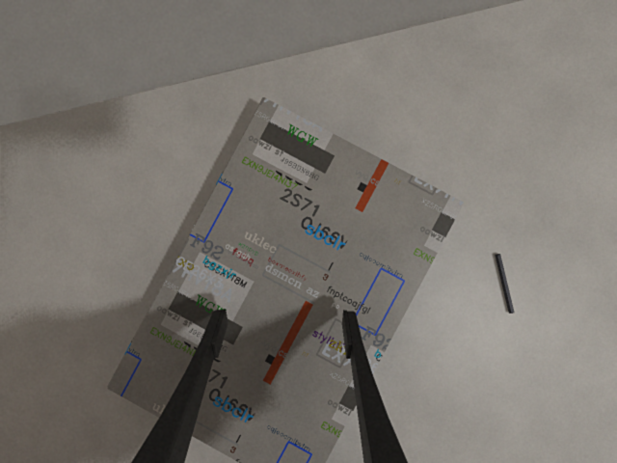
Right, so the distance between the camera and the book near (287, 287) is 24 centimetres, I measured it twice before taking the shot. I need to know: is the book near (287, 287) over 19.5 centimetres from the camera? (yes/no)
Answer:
Yes.
